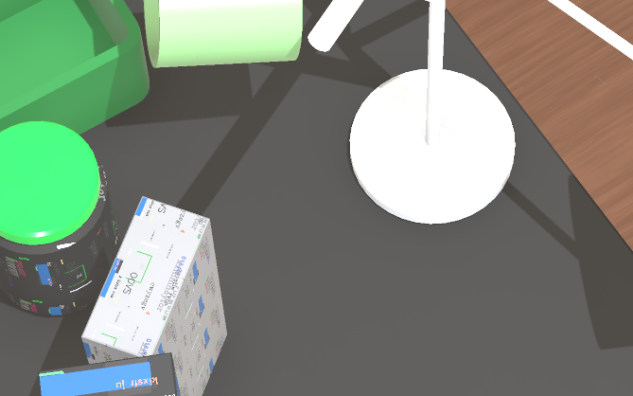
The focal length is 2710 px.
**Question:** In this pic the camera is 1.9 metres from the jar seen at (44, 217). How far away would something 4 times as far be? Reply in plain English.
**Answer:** That comes to 7.6 metres.

